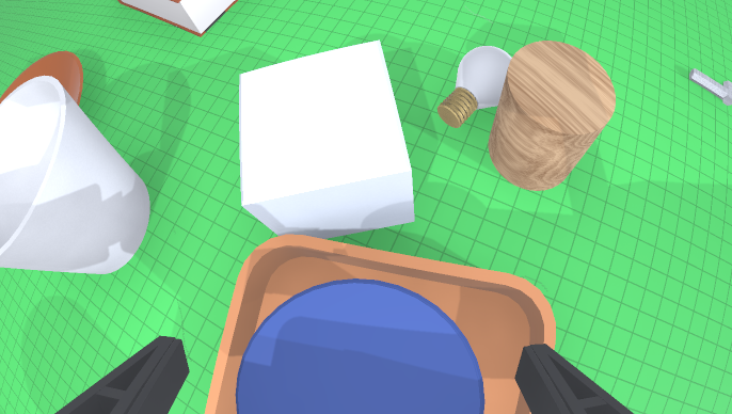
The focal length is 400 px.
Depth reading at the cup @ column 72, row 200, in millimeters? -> 132 millimeters, roughly.
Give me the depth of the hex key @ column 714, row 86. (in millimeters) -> Its depth is about 172 millimeters.
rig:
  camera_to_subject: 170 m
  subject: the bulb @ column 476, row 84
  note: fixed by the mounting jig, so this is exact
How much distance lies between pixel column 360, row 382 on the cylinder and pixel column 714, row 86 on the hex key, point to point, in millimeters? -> roughly 258 millimeters
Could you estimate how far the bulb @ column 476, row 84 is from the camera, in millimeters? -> I think there's been a mix-up: it looks like 170 millimeters, not 170 m.
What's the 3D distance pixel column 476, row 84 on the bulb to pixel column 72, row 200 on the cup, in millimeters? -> Roughly 179 millimeters.
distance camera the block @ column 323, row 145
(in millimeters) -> 131 millimeters.
